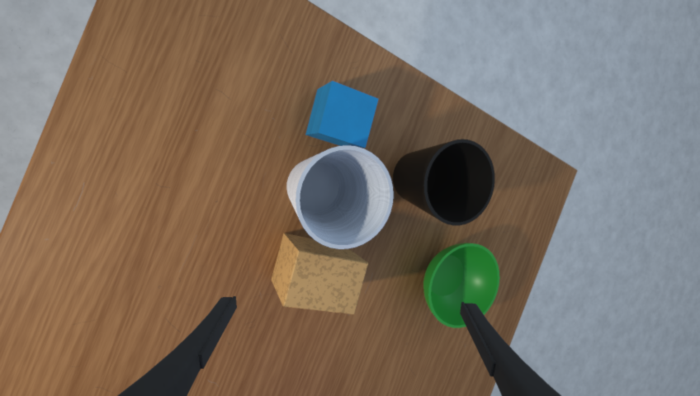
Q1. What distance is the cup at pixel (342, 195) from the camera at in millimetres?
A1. 338

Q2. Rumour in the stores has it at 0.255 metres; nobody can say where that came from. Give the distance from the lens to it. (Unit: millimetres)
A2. 338

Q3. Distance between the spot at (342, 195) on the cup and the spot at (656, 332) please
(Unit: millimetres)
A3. 2772

